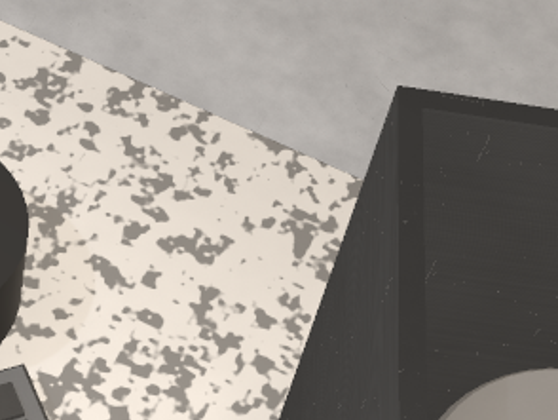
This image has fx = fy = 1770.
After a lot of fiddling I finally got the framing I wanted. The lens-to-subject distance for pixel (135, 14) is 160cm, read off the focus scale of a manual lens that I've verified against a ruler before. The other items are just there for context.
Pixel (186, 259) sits 61.6cm from the camera.
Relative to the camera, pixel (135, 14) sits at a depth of 160cm.
